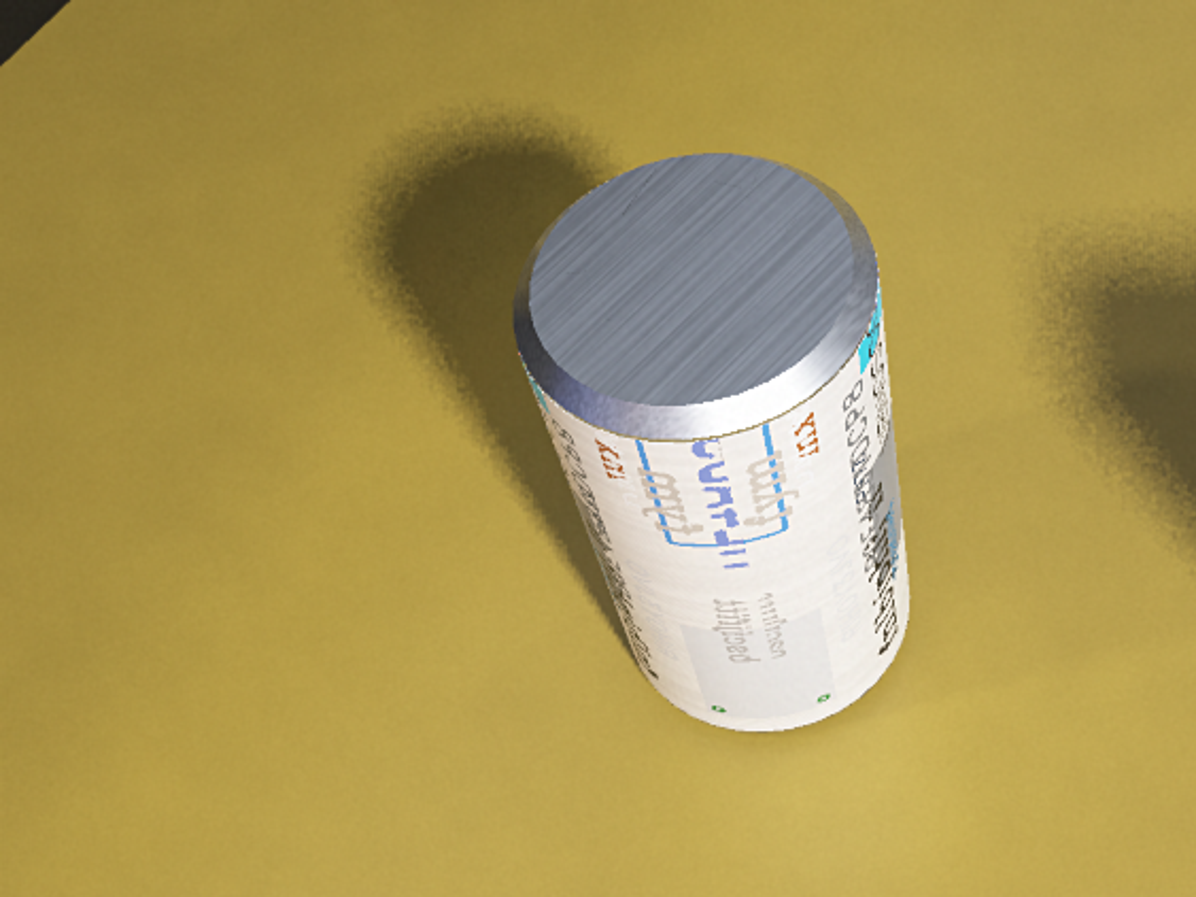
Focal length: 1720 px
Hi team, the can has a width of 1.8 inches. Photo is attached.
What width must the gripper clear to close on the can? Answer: 1.8 inches
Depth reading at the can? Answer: 8.2 inches
